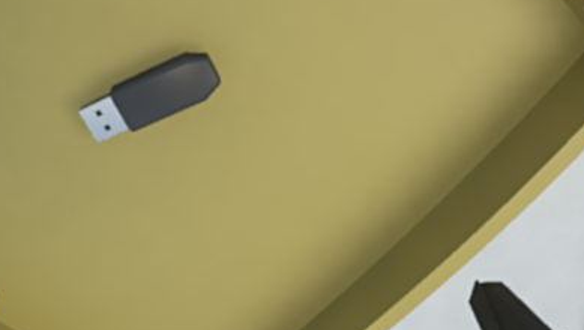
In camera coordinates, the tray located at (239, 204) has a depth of 197mm.
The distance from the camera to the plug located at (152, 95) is 168mm.
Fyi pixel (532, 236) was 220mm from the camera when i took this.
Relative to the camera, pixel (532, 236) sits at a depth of 220mm.
